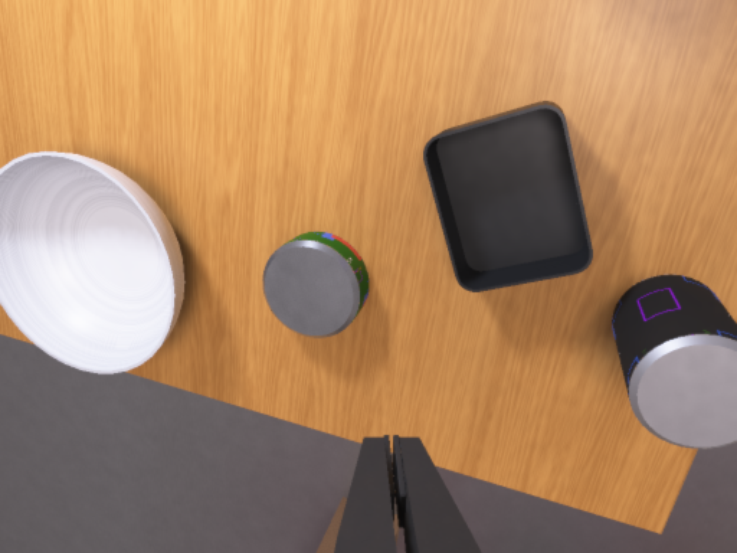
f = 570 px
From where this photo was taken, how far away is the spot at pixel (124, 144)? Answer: roughly 50.6 cm
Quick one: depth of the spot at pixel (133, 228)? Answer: roughly 52.8 cm
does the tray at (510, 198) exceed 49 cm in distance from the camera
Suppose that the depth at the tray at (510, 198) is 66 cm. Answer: yes
